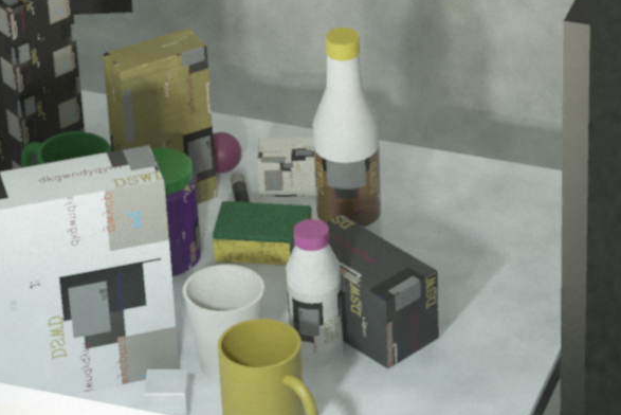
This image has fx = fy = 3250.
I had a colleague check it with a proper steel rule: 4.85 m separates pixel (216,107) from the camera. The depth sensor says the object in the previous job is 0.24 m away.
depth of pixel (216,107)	4.85 m
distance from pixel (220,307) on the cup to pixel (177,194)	0.18 m
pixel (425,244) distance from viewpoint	4.25 m
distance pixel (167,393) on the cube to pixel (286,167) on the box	0.5 m
